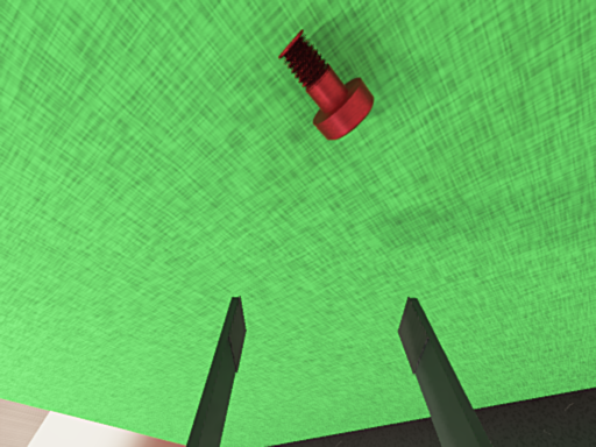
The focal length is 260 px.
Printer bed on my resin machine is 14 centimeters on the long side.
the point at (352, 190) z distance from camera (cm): 13.4
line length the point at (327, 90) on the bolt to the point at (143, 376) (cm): 34.5
